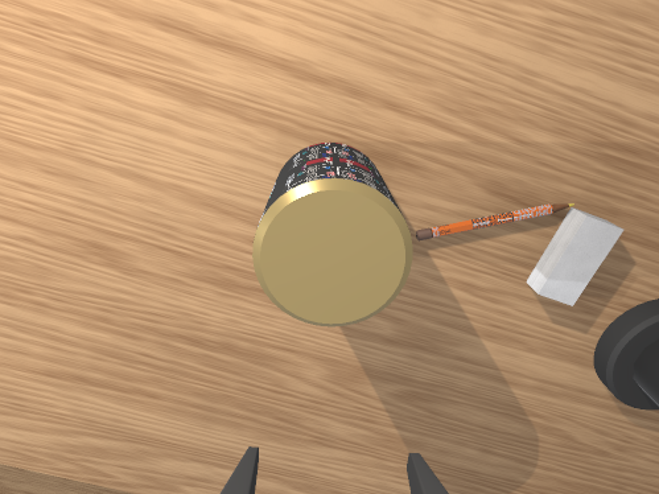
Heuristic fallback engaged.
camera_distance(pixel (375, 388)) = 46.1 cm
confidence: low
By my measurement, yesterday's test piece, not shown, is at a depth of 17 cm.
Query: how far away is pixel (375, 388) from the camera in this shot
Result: Roughly 36.7 cm.
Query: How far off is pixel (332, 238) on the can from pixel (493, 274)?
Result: Roughly 17.6 cm.
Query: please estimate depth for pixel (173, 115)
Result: Roughly 28.8 cm.
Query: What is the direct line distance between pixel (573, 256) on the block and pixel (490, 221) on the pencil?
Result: Roughly 5.9 cm.
